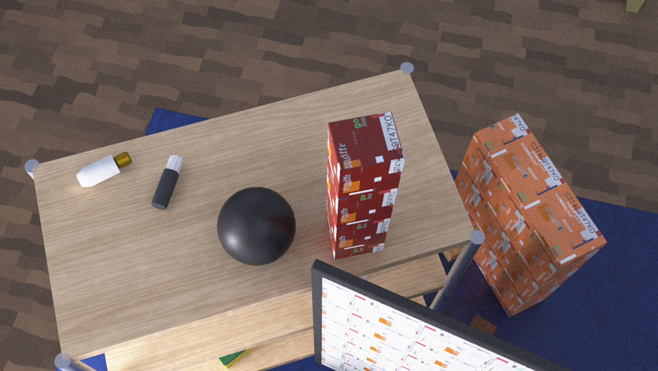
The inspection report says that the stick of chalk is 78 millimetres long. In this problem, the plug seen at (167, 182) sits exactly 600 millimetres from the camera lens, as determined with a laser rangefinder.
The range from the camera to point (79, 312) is 569 millimetres.
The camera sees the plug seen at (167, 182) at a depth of 600 millimetres.
